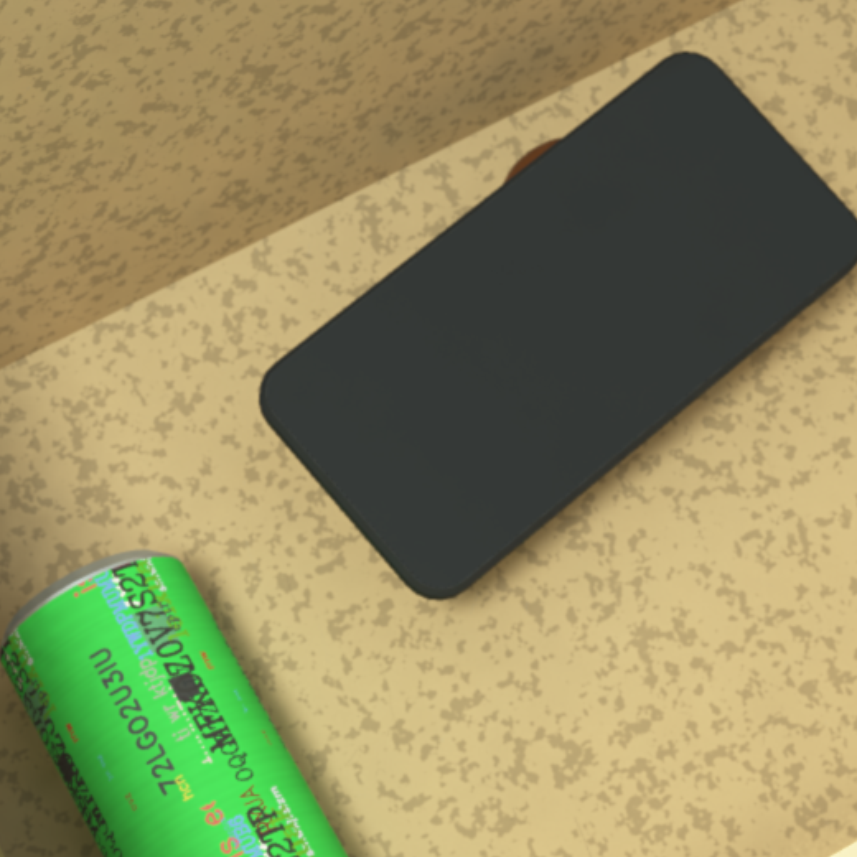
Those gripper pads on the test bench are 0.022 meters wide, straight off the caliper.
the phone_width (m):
0.076
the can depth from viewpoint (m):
0.554
